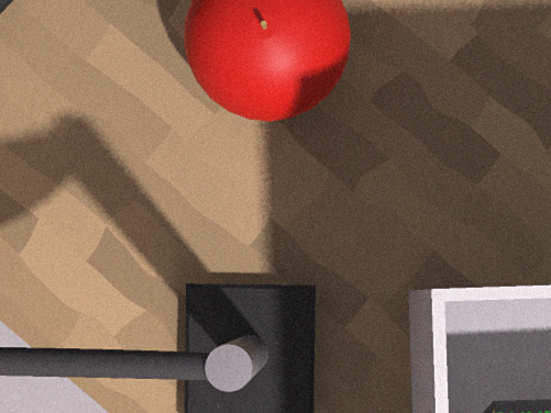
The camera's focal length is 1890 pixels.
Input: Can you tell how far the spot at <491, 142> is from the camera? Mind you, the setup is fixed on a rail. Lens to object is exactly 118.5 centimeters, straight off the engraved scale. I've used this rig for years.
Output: 118.5 centimeters
